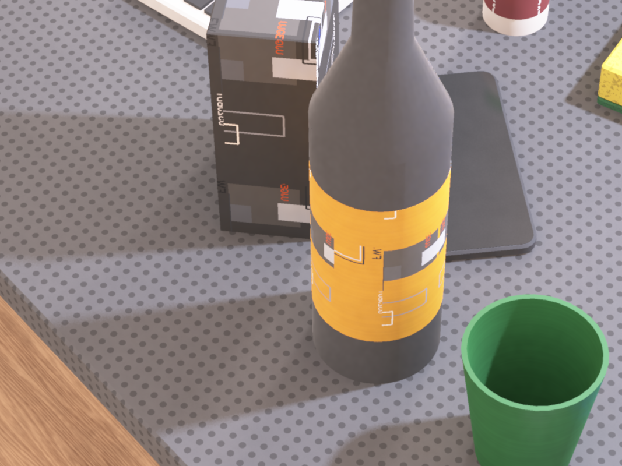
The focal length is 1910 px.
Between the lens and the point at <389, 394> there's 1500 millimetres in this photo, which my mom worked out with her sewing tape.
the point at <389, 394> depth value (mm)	1500
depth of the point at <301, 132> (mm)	1510
